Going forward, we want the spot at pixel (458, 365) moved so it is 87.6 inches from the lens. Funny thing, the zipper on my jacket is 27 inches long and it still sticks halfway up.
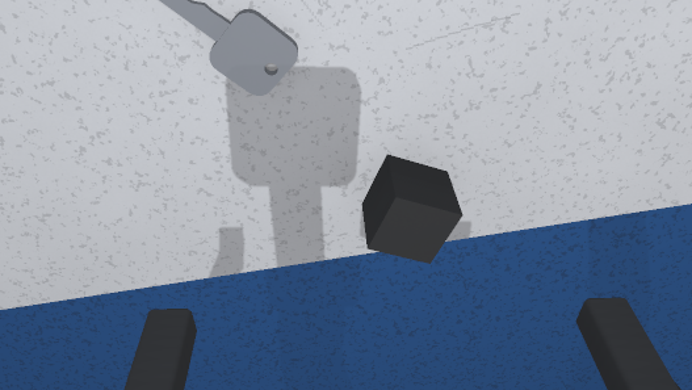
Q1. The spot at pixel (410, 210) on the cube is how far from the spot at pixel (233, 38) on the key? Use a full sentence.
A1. As the crow flies, the spot at pixel (233, 38) on the key to the spot at pixel (410, 210) on the cube is 2.9 inches.

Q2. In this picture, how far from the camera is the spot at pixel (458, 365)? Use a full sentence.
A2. Seen from the camera, the spot at pixel (458, 365) lies at a depth of 58.4 inches.

